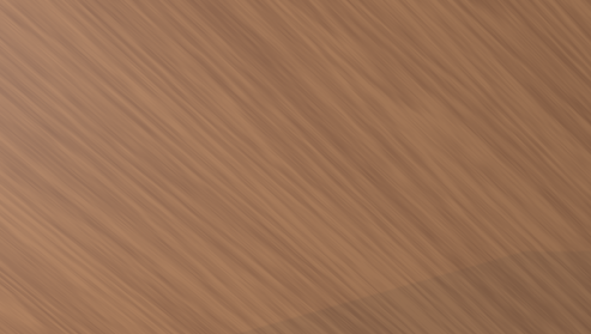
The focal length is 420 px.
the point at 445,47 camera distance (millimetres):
135
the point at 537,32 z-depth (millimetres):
135
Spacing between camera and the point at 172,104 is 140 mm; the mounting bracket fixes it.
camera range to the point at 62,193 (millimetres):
140
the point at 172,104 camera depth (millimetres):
140
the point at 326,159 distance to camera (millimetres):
140
